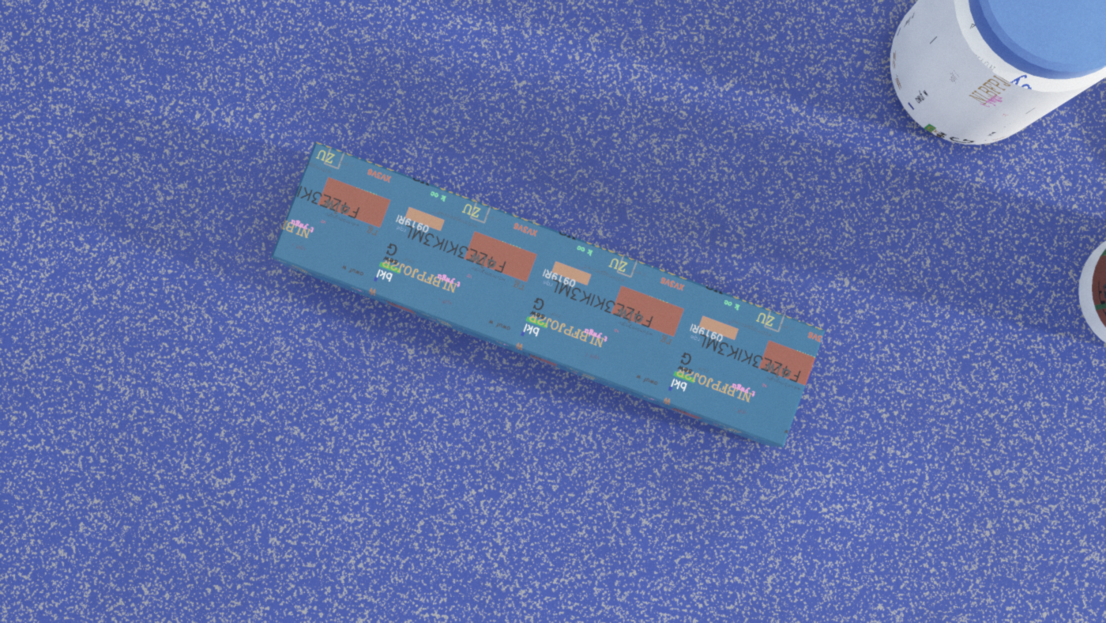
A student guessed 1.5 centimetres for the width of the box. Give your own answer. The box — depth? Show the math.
True span ≈ 4.5 cm
Edge pixels: (525, 355), (569, 236)
Apparent span = √((569 - 525)² + (355 - 236)²) = 127 px
Focal length ≈ 1610 px
Depth = focal length × true span / apparent span = 1610 × 4.5 / 127 = 57.0 cm
